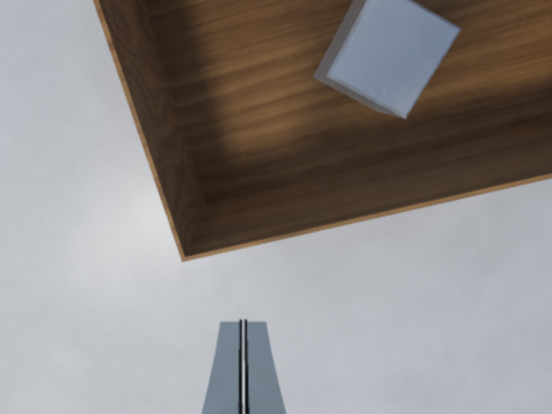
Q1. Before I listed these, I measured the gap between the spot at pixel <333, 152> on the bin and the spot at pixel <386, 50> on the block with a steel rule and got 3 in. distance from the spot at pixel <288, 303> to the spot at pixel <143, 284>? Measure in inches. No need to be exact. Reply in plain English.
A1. I get 4 in.

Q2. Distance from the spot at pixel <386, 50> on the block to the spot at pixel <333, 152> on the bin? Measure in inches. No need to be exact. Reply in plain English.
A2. Straight line: 3 in.

